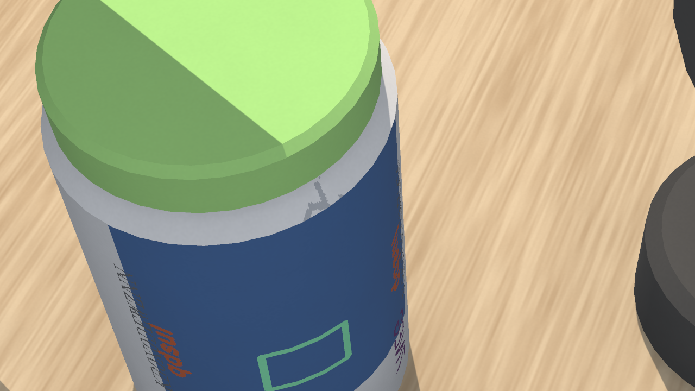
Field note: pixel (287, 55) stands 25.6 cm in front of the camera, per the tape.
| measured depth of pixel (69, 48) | 26.1 cm. |
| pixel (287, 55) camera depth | 25.6 cm. |
